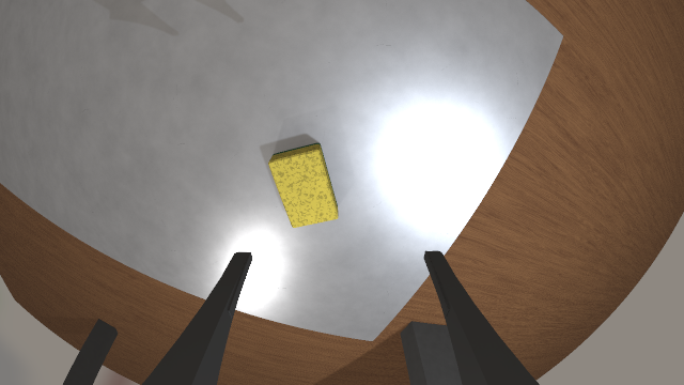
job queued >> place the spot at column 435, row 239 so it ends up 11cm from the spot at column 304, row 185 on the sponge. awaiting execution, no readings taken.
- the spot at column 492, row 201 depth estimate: 121.5cm
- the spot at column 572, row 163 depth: 112.5cm
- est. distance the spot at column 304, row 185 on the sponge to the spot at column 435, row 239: 25.4cm
